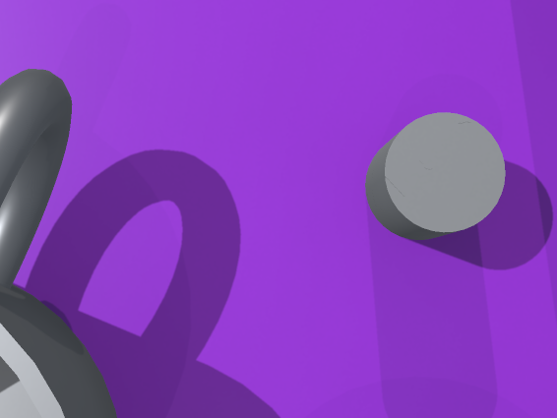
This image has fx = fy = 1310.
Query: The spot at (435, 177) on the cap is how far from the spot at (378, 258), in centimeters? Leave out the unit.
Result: 3.2
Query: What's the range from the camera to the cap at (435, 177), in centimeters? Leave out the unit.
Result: 23.7
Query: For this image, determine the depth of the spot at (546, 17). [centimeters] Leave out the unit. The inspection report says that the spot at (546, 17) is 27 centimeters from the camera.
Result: 27
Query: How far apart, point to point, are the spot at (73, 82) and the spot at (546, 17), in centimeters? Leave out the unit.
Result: 9.7
